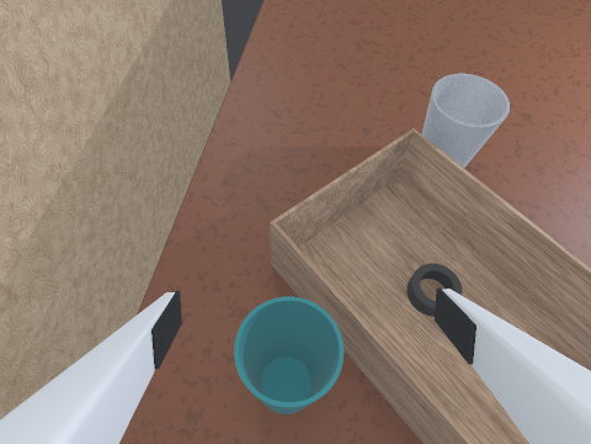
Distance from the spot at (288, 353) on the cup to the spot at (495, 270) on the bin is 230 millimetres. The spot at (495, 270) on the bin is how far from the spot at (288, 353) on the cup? 230 millimetres
